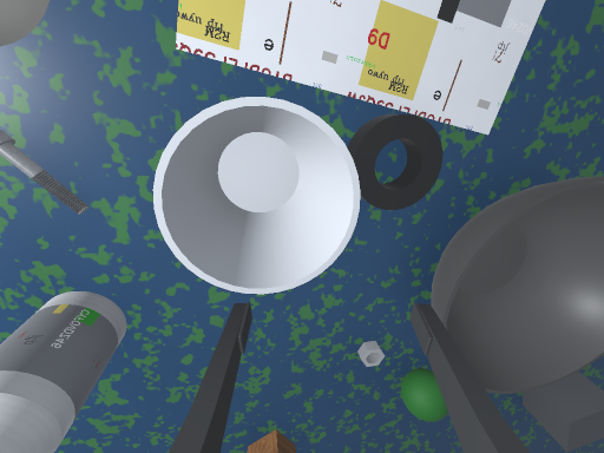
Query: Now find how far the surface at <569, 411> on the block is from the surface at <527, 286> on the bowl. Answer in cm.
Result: ~14.2 centimetres
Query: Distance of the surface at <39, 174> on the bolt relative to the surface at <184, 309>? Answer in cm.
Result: ~12.2 centimetres
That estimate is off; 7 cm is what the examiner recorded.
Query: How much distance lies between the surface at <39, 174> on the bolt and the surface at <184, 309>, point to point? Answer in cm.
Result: 7 centimetres
